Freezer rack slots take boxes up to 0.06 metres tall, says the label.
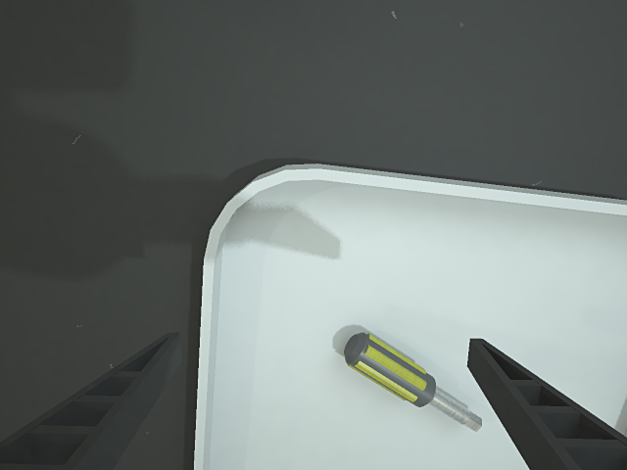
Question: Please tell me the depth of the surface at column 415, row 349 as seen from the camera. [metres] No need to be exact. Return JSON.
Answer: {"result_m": 0.23}

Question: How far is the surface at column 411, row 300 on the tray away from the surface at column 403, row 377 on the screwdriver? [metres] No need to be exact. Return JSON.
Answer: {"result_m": 0.04}

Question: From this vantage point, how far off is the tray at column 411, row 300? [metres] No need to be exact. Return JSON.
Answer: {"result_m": 0.22}

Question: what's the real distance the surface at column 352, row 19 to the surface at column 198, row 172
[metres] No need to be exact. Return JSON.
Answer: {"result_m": 0.1}

